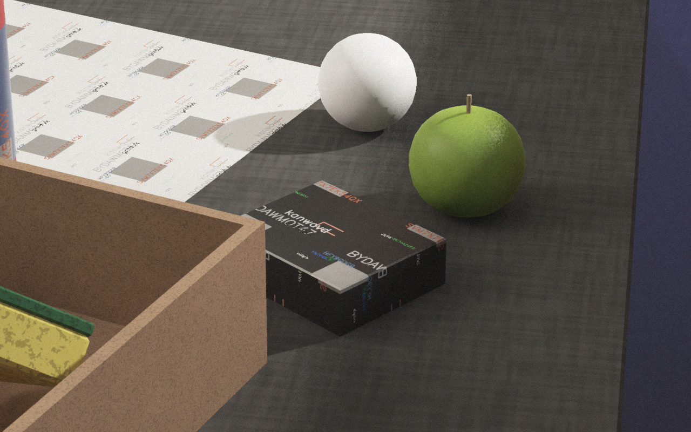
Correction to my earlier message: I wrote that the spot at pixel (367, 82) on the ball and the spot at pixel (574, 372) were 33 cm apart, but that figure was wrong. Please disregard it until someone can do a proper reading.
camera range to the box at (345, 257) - 101 cm
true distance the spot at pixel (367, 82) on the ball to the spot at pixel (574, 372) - 26 cm
